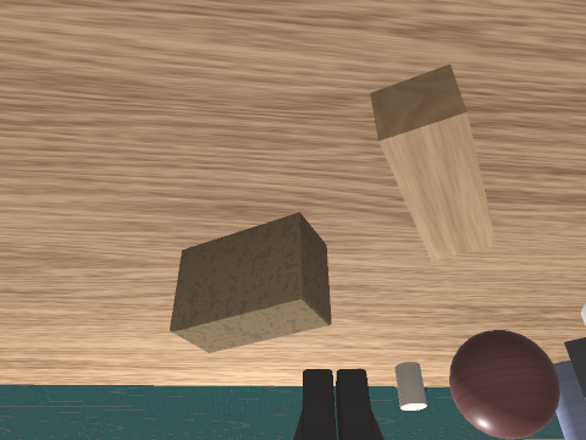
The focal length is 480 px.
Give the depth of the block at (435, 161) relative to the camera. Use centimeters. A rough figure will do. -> 15 centimeters.
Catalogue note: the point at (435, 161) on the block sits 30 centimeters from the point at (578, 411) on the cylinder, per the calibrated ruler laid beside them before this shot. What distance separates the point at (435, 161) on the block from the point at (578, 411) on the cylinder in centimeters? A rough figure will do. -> 30 centimeters.
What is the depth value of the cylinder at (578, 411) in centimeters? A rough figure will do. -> 35 centimeters.
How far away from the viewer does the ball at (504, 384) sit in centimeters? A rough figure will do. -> 27 centimeters.
